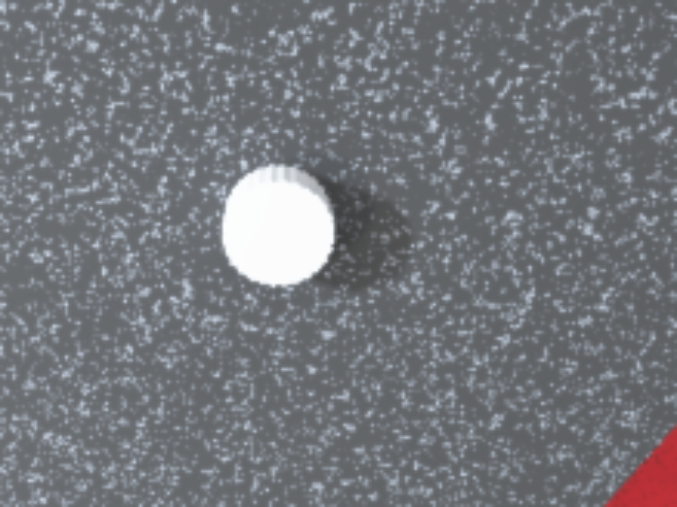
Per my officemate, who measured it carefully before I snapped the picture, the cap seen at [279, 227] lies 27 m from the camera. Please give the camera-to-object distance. About 26.8cm, going by the photo. Is 27 m a typo?
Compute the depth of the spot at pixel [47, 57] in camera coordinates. roughly 25.9cm
